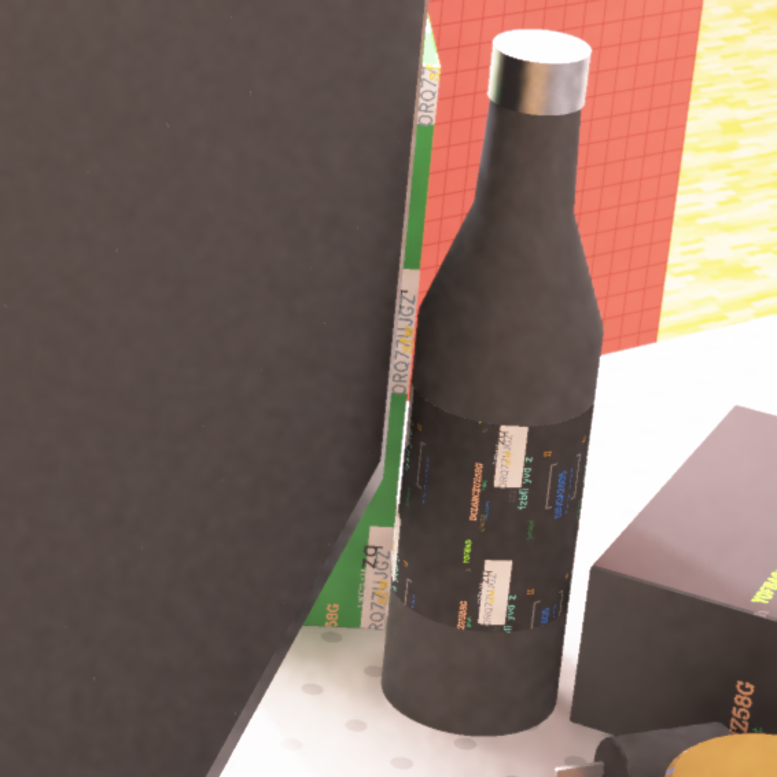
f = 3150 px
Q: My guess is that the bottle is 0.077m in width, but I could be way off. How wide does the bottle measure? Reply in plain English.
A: Maybe 0.059m.
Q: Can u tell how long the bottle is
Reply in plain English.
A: It measures roughly 0.235m.
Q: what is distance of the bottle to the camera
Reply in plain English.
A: That's 0.995m.
